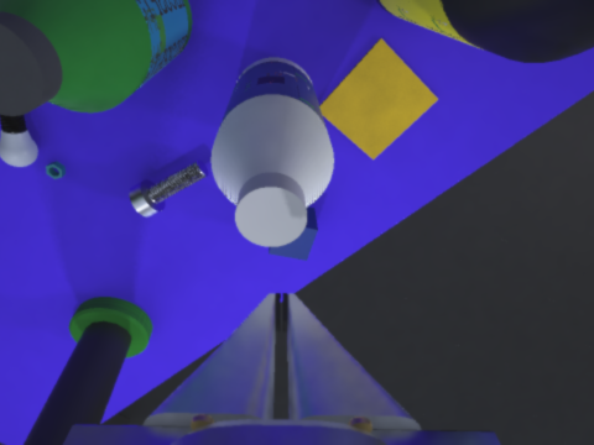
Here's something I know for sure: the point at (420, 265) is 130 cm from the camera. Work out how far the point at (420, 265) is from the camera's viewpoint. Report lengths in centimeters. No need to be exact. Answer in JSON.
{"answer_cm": 130}

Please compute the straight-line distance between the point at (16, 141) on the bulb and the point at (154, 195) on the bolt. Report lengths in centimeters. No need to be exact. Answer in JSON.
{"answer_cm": 11}

